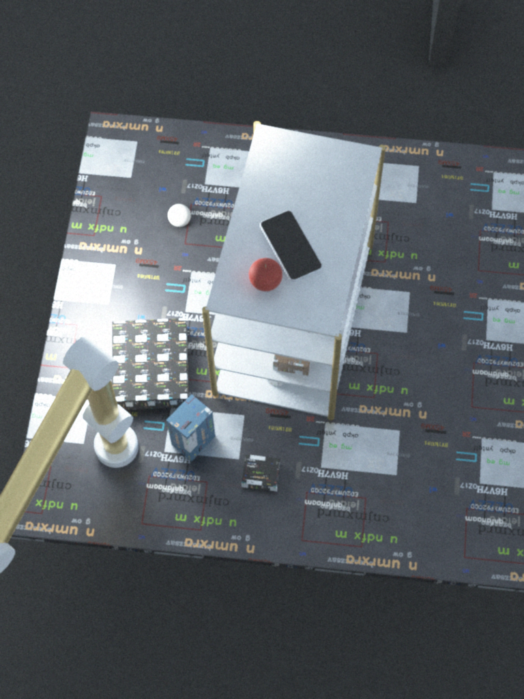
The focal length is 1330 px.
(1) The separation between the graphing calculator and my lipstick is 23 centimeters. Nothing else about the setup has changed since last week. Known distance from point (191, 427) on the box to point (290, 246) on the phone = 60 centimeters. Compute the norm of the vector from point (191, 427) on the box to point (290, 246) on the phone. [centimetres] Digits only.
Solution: 60
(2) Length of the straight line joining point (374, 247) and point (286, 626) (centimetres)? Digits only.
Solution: 141
